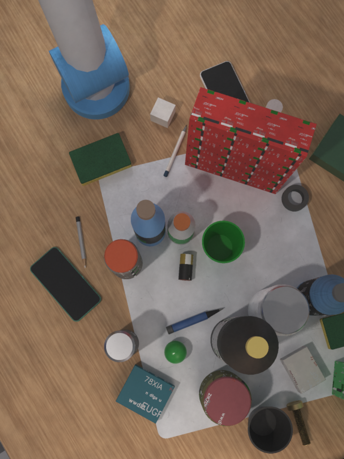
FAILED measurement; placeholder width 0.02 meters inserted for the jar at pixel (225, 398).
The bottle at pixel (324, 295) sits 0.95 meters from the camera.
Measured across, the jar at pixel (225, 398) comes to 0.09 meters.
